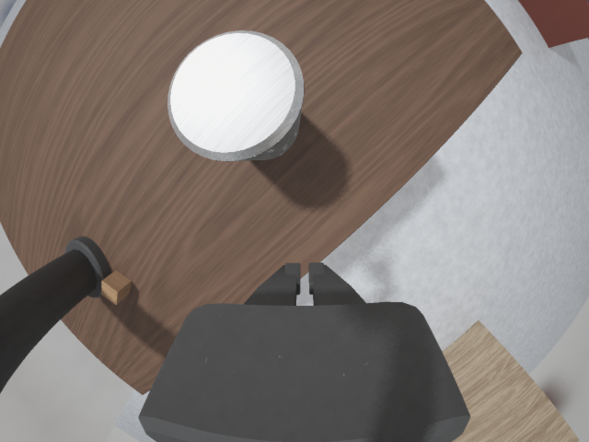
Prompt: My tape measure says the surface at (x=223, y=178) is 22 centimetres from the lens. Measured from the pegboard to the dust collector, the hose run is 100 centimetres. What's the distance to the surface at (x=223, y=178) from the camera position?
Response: 22 centimetres

